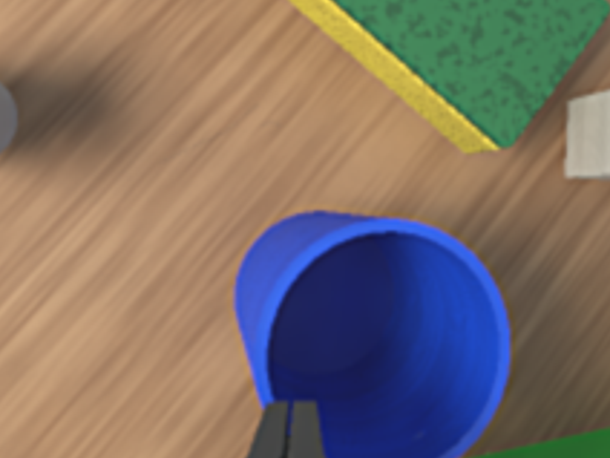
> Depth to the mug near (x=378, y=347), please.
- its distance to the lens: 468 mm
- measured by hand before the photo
I'll go with the given 468 mm.
